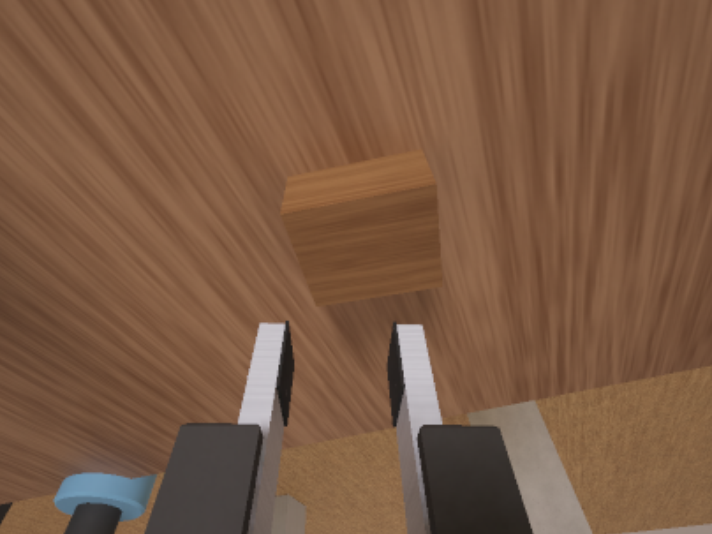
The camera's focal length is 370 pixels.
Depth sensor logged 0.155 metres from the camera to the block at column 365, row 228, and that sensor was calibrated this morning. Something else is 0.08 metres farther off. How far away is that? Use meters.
0.235 metres
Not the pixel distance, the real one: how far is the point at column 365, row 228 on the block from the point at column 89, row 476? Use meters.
0.446 metres
